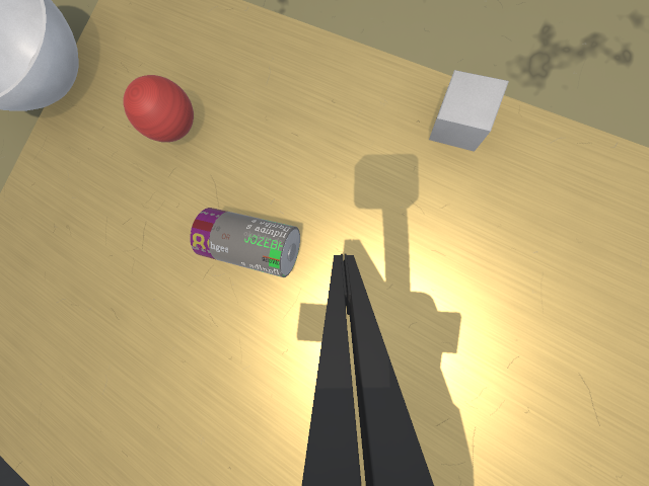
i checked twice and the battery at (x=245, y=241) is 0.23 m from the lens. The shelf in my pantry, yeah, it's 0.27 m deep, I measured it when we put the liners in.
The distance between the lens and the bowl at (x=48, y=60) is 0.28 m.
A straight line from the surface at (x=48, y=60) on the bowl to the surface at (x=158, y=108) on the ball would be 0.15 m long.
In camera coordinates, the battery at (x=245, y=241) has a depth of 0.23 m.
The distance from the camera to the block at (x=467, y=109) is 0.21 m.
